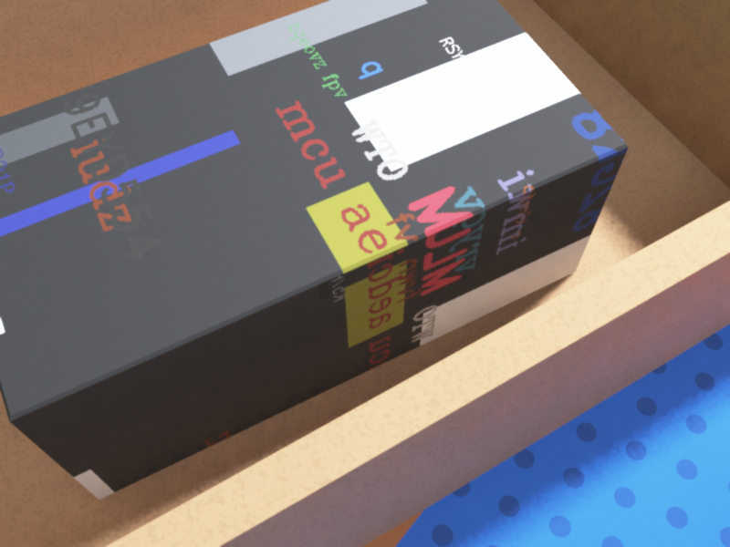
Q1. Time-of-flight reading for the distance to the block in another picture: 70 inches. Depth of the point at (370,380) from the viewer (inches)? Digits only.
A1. 9.5

